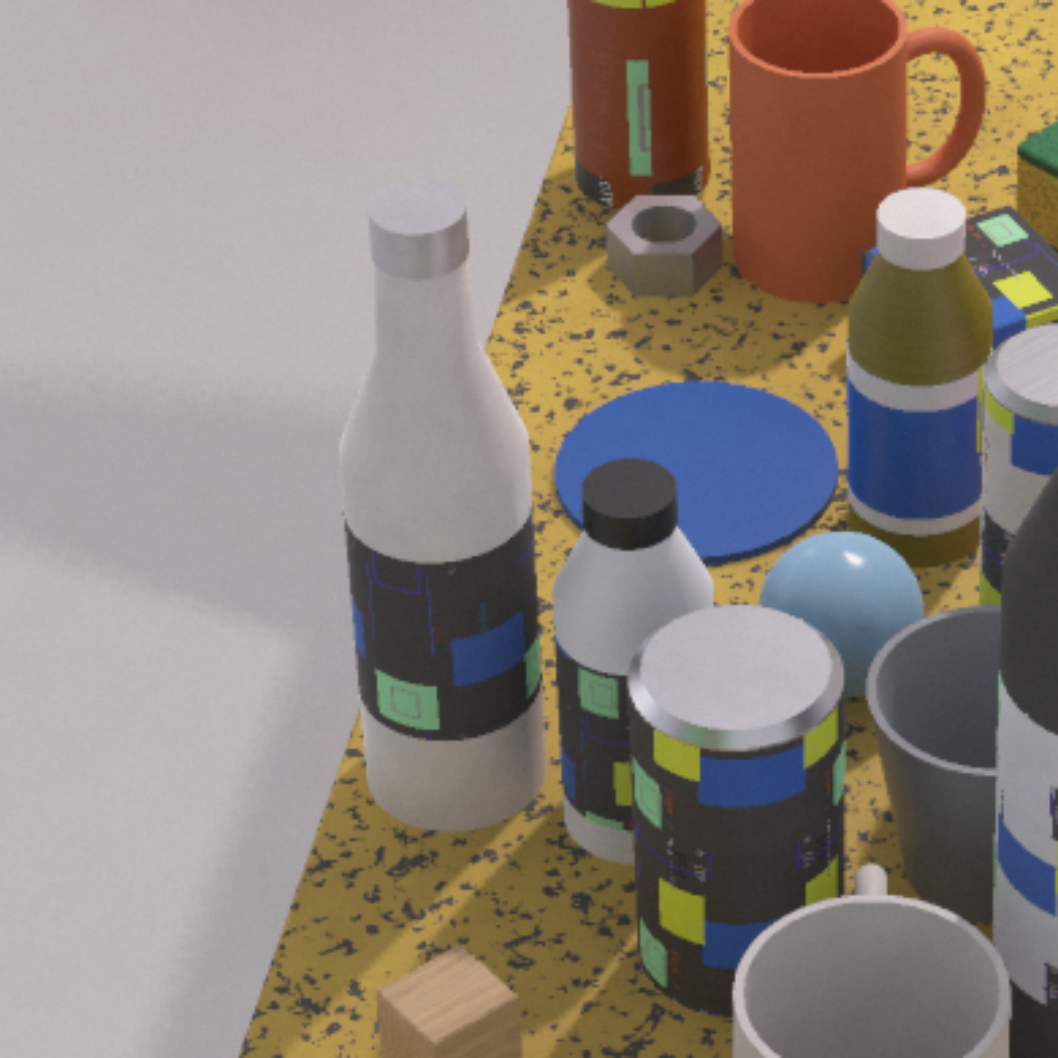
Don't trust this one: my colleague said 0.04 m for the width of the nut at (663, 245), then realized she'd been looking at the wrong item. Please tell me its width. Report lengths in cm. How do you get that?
Distance ≈ 174.5 cm
Edges: (609, 245), (720, 245)
Apparent size = 720 - 609 = 111 px
Focal length ≈ 4590 px
Actual size = distance × apparent size / focal length = 174.5 × 111 / 4590 = 4.2 cm
